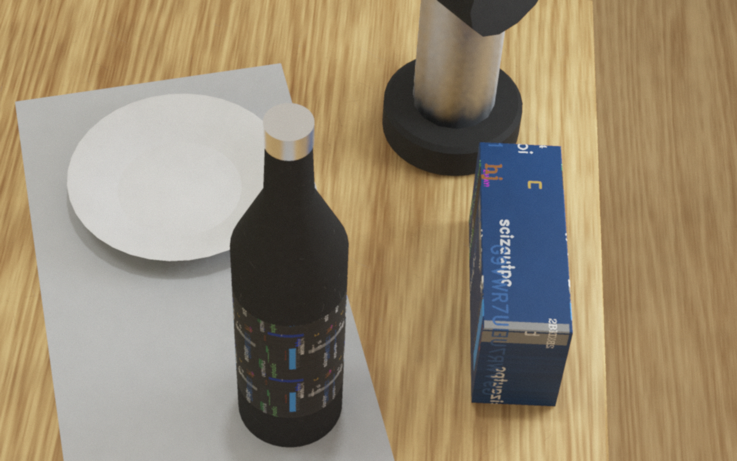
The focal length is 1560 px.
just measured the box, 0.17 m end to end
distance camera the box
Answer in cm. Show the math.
Physical size = 17.0 cm (from the question)
Endpoints: (518, 144), (522, 404)
Size in the image = sqrt((522 - 518)**2 + (404 - 144)**2) = 260 px
Depth = focal length * physical size / size in the image = 1560 * 17.0 / 260 = 102.0 cm
